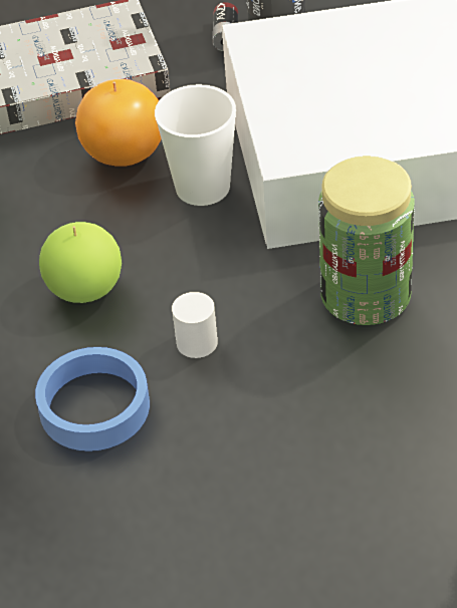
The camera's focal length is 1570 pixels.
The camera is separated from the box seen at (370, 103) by 1.4 metres.
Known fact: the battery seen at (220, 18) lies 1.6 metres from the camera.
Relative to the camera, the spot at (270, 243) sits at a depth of 1.4 metres.
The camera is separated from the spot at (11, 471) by 1.2 metres.
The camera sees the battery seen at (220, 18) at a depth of 1.6 metres.
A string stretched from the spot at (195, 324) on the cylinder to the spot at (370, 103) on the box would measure 0.3 metres.
